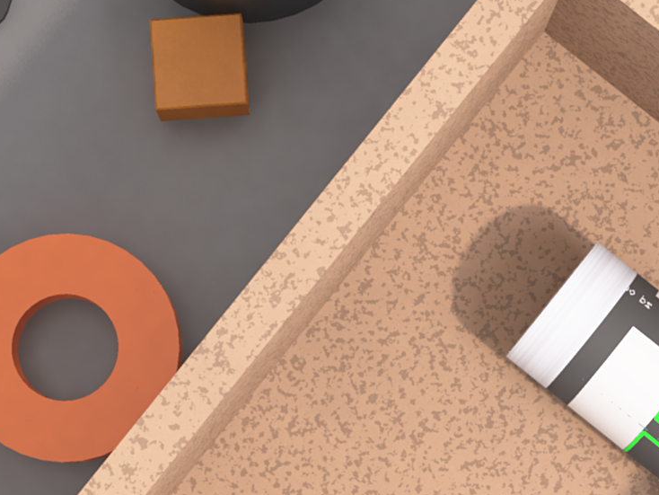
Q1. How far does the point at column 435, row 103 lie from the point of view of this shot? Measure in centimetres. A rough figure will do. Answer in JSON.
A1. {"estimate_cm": 80}

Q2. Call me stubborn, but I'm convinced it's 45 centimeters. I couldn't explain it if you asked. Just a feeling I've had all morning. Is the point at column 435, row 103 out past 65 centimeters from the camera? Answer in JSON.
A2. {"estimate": true}

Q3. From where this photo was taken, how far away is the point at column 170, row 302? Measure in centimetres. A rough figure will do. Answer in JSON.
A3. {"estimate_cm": 90}

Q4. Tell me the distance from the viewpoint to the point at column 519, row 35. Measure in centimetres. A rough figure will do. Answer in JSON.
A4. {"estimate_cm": 82}

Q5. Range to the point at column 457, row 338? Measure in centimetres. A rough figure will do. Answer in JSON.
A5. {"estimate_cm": 91}

